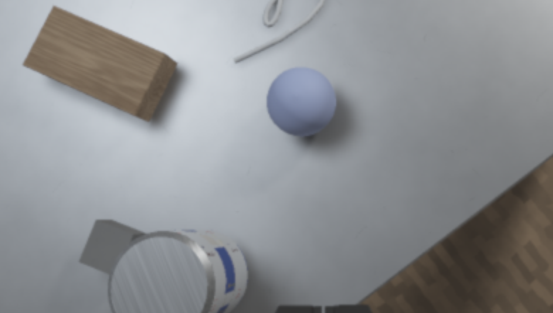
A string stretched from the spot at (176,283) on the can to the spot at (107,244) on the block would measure 11.8 centimeters.
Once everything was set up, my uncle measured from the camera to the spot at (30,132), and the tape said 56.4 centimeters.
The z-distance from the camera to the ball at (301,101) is 47 centimeters.
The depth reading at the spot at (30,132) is 56.4 centimeters.
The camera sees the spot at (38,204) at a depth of 55.5 centimeters.
